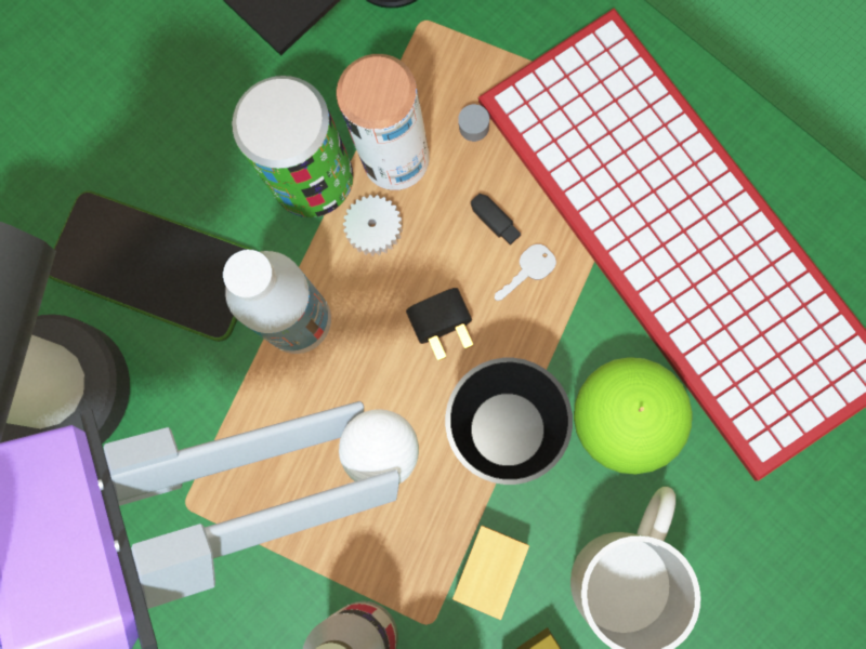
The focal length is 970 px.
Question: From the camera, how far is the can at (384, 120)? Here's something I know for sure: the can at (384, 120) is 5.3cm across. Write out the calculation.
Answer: Physical span = 5.3 cm (your figure)
Edge pixels: (349, 129), (421, 115)
Span in the image = √((421 - 349)² + (129 - 115)²) = 73 px
Distance from the camera = focal length · physical span / span in the image = 970 · 5.3 / 73 = 70.4 cm
